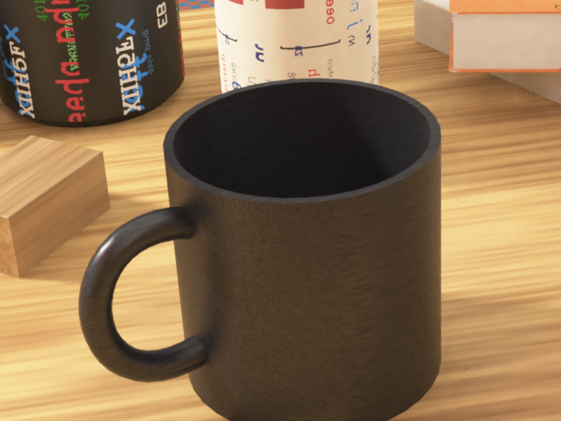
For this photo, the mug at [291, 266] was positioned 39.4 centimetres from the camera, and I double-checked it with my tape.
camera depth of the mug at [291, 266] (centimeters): 39.4
